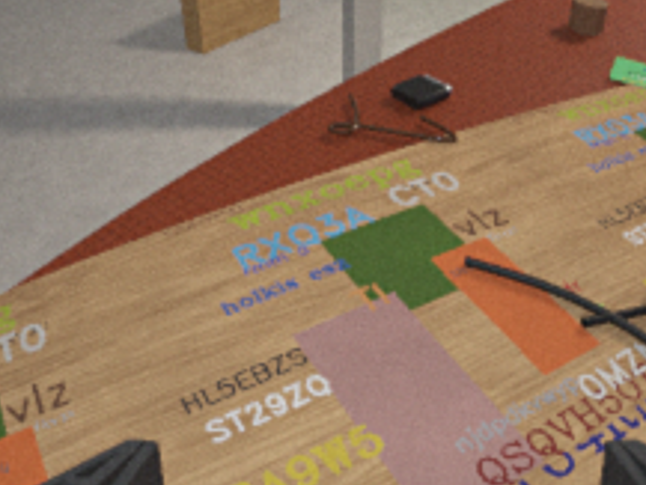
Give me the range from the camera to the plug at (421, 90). Maybe 525 millimetres.
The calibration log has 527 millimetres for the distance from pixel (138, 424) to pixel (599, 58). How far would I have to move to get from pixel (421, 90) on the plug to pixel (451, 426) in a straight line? It comes to 304 millimetres.
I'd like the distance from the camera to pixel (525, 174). That's 449 millimetres.
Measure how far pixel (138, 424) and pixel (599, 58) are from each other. I'll go with the given 527 millimetres.
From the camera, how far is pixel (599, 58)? 604 millimetres from the camera.
